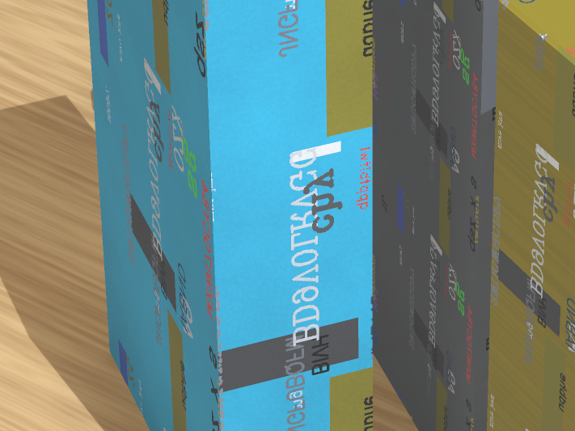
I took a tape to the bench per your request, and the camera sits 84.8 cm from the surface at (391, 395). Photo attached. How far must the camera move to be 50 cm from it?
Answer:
34.8 cm
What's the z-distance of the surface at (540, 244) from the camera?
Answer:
69.7 cm
